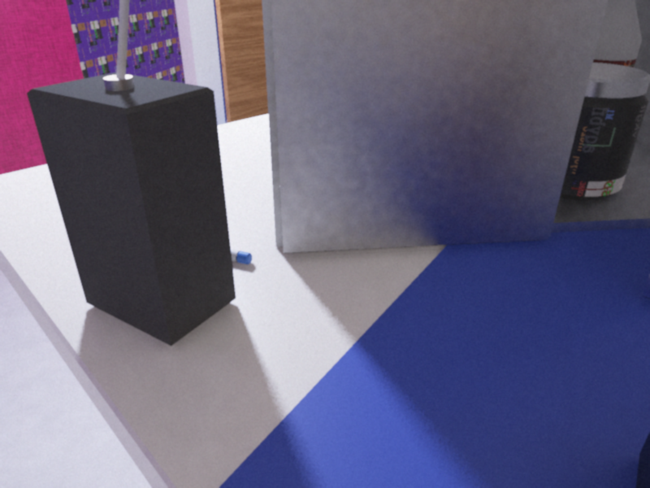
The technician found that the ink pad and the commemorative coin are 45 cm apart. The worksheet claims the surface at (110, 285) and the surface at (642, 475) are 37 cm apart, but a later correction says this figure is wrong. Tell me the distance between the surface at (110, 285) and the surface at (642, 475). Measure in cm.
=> Just about 26.8 cm.
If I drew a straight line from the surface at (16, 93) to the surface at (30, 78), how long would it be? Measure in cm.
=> Around 8 cm, point to point.
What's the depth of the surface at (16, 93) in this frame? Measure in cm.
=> I'd estimate 195.9 cm.
